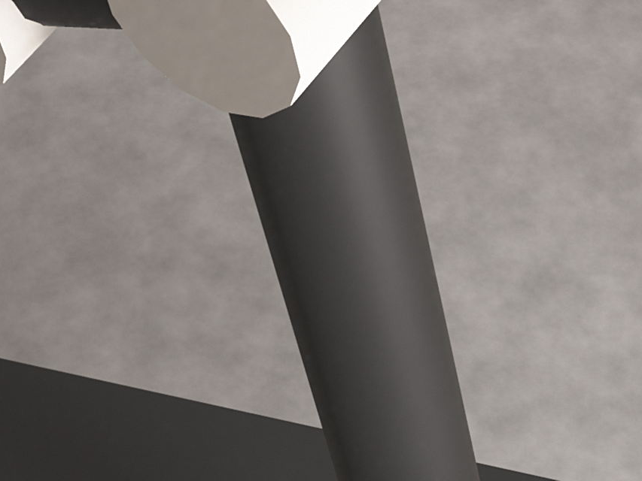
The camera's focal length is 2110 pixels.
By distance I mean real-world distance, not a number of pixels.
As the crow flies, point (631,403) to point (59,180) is 0.736 m.
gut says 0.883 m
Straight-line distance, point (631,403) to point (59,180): 0.736 m.
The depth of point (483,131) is 2.602 m.
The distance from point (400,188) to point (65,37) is 1.98 m.
